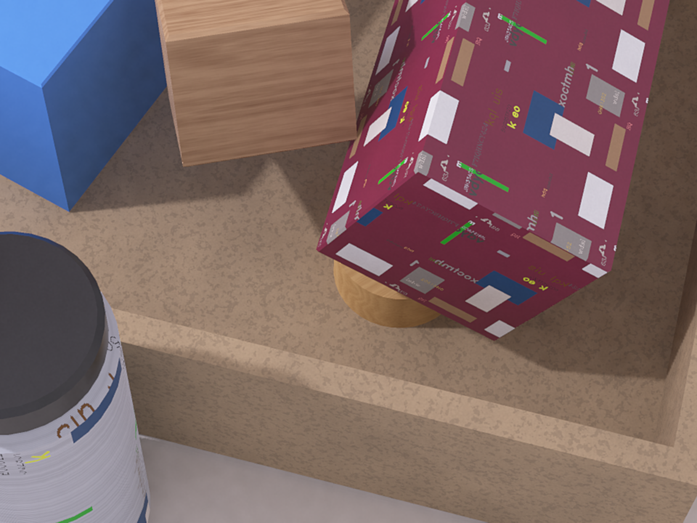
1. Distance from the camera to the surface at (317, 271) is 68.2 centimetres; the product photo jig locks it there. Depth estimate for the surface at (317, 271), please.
68.2 centimetres
